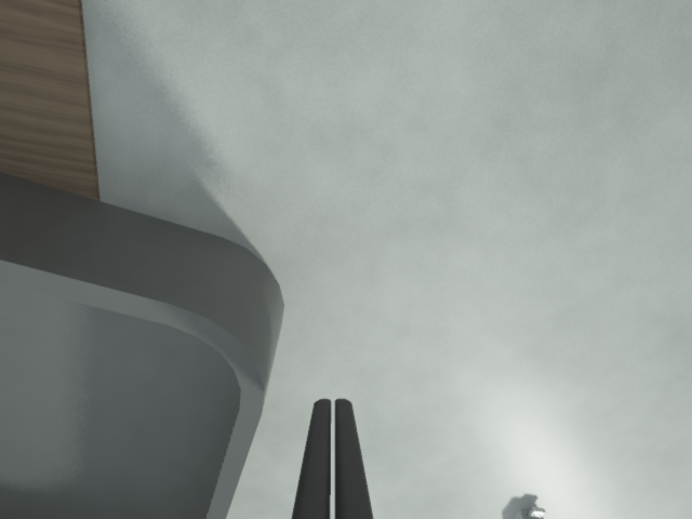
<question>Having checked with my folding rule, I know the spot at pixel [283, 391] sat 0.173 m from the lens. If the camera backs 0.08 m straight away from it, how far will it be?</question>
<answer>0.253 m</answer>
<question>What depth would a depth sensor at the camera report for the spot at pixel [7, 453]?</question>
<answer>about 0.18 m</answer>
